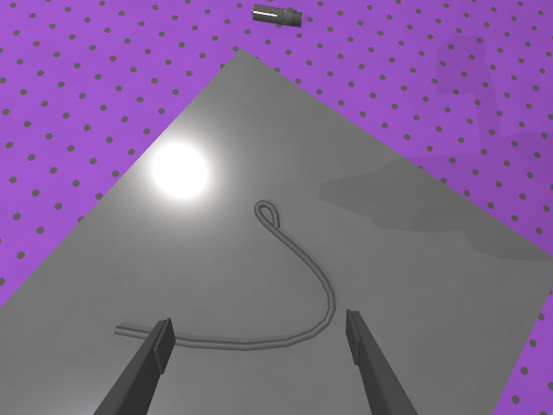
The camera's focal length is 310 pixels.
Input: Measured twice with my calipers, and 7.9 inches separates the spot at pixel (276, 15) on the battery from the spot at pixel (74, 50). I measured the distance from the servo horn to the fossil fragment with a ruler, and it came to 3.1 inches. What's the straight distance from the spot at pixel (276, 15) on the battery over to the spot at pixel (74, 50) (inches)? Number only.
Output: 7.9
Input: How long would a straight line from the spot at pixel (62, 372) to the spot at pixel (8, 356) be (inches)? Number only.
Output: 1.7
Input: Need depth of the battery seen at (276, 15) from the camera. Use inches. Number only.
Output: 12.2
